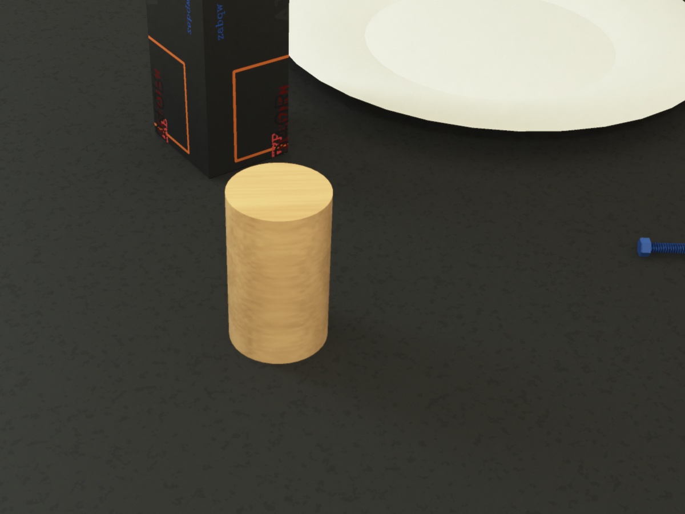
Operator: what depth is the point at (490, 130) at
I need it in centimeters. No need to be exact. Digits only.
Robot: 50
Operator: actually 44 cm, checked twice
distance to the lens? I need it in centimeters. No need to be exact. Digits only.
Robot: 44
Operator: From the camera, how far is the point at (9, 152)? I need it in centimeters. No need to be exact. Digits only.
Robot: 41
